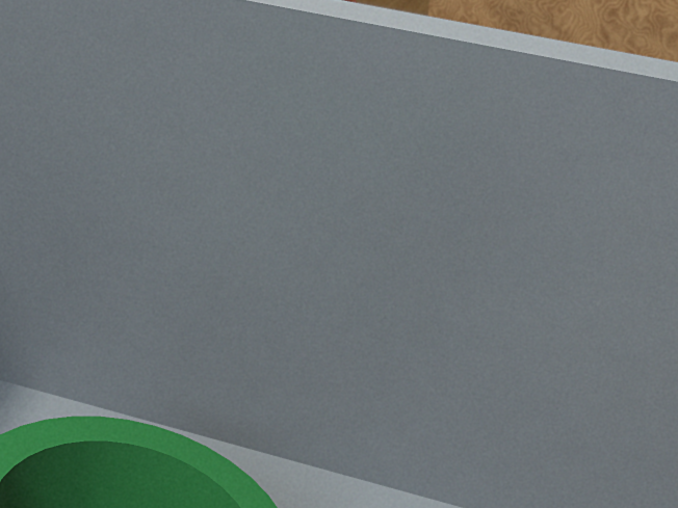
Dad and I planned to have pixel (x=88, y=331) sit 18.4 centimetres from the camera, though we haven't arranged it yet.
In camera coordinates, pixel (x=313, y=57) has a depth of 39.8 centimetres.
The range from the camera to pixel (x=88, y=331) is 52.5 centimetres.
